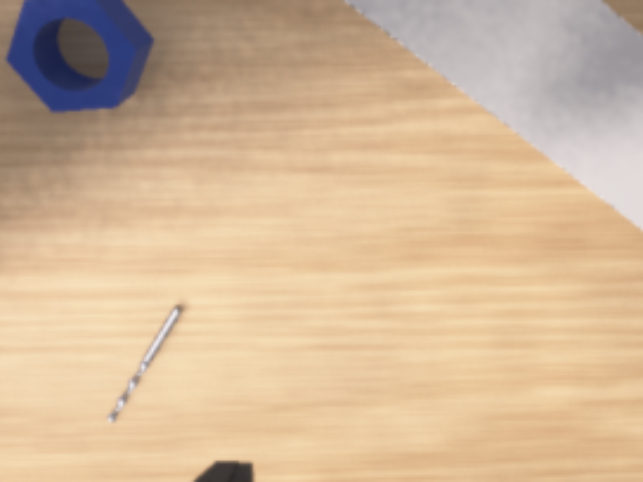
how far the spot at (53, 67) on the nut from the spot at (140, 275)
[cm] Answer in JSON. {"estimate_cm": 7}
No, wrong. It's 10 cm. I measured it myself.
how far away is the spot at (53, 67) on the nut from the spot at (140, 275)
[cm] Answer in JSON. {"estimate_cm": 10}
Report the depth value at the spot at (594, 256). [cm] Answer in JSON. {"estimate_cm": 37}
